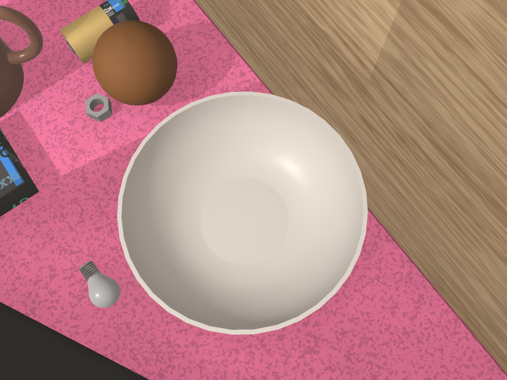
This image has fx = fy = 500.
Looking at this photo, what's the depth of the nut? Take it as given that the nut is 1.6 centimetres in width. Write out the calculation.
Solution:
Actual size = 1.6 cm, as given
Opposite edges: (88, 114), (109, 100)
Size in the image = √((109 - 88)² + (114 - 100)²) = 25 px
Distance = focal length × actual size / size in the image = 500 × 1.6 / 25 = 32.0 cm
